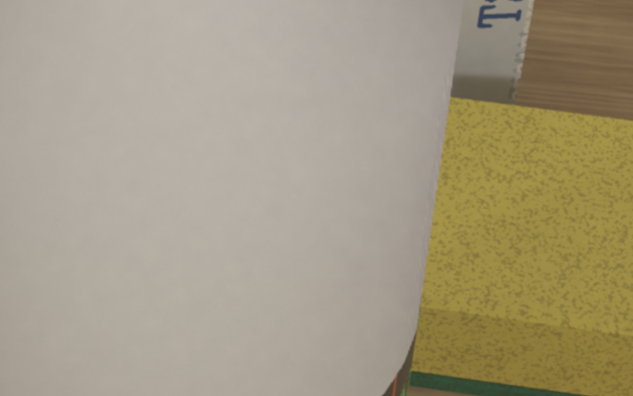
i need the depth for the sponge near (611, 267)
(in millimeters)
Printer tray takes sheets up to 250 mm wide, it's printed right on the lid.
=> It's 572 mm away.
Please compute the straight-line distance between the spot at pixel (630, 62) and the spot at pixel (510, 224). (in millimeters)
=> They're about 112 mm apart.
